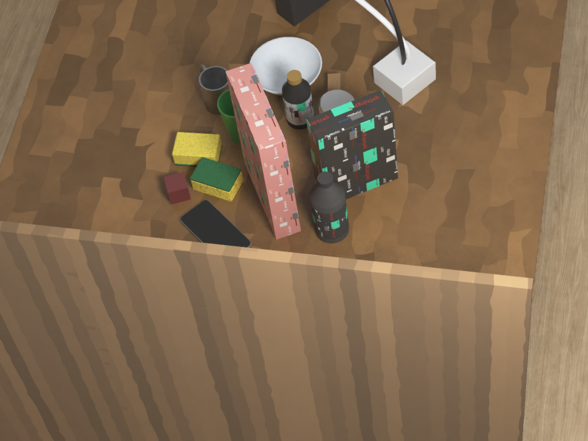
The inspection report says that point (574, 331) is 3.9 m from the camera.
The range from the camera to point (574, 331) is 3.9 m.
